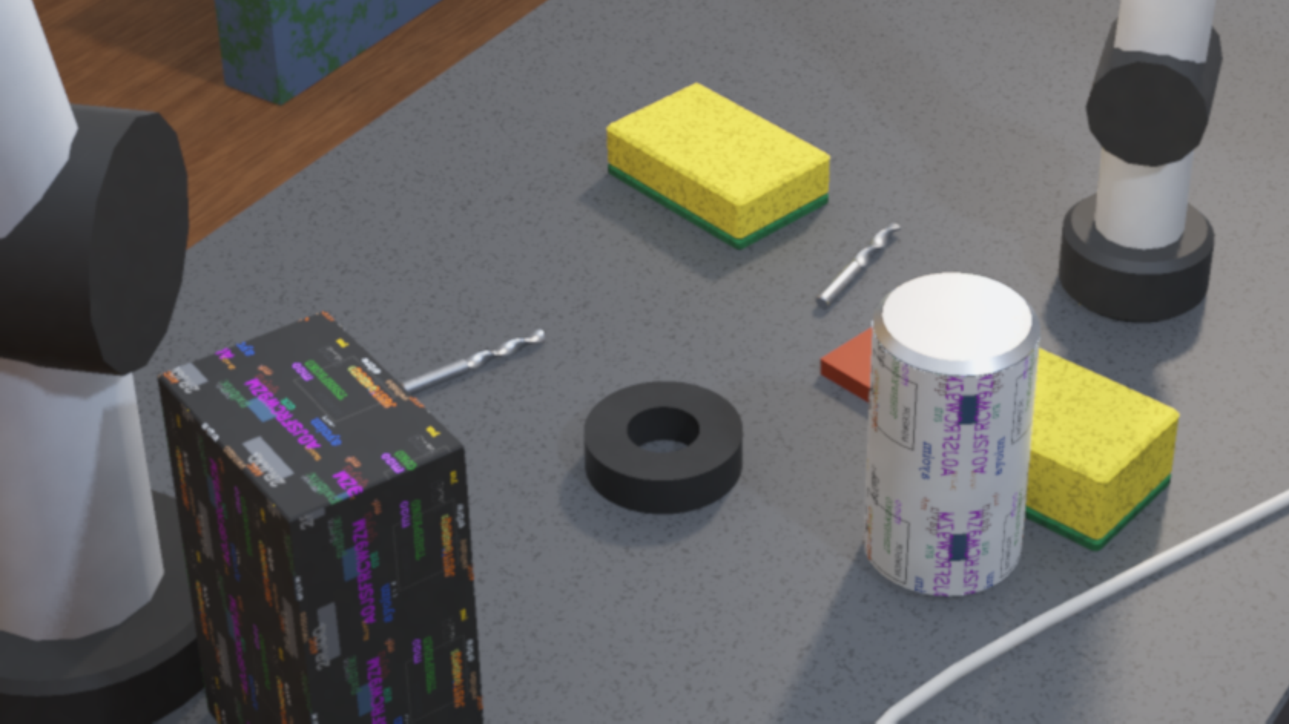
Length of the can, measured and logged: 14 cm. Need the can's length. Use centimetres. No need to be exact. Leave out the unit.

14

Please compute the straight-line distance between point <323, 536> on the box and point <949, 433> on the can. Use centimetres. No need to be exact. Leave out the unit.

28

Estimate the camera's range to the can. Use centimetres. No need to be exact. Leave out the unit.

105

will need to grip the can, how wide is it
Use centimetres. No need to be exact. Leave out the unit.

7

